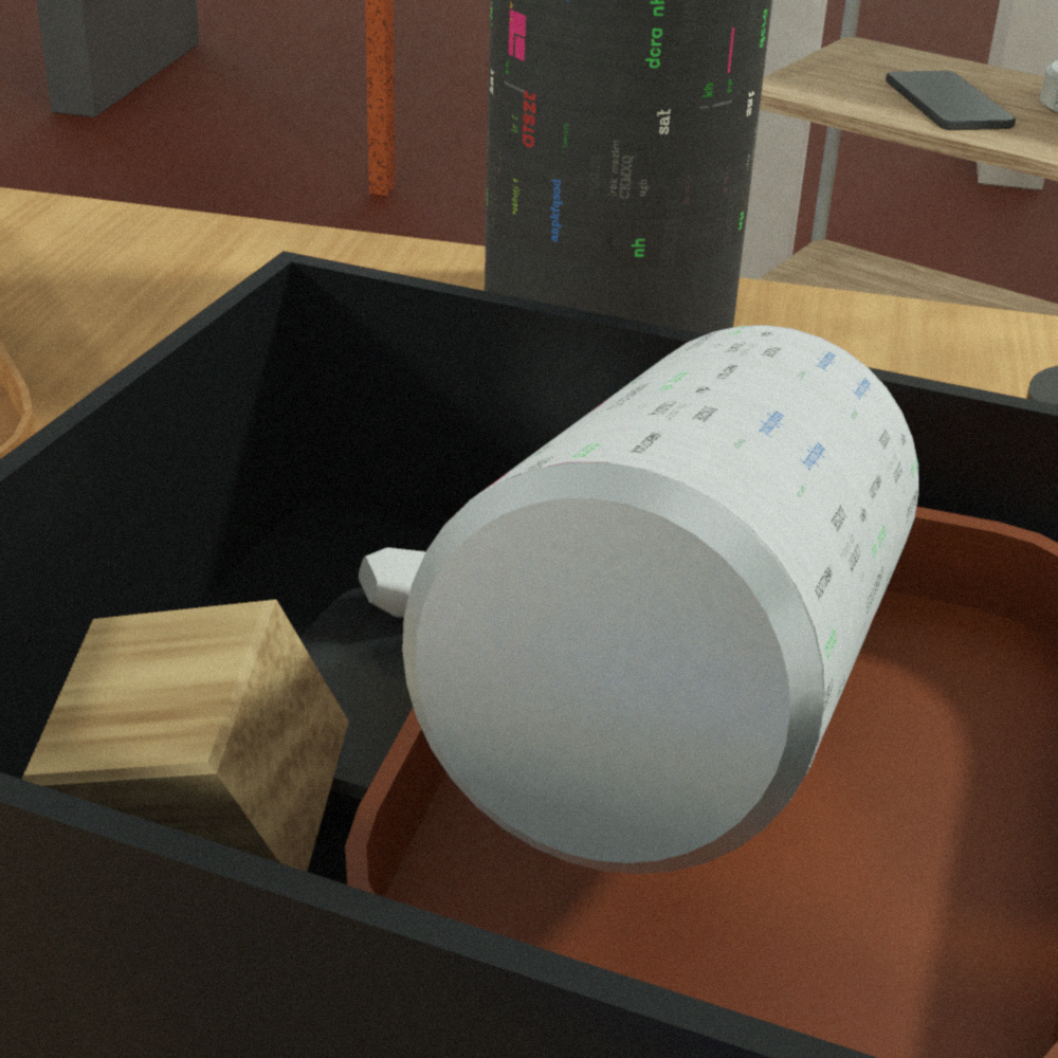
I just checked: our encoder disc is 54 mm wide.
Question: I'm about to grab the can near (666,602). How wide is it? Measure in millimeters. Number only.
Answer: 66

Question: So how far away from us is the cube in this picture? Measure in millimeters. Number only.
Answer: 278

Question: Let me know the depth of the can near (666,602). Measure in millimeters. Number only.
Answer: 224

